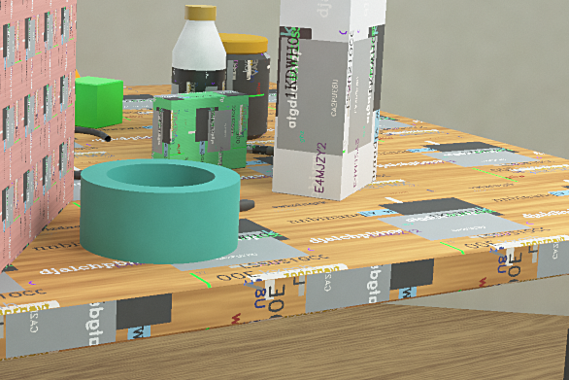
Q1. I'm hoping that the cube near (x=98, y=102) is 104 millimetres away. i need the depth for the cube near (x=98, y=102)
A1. Its depth is about 1244 millimetres.

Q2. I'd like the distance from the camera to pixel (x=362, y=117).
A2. Maybe 1004 millimetres.

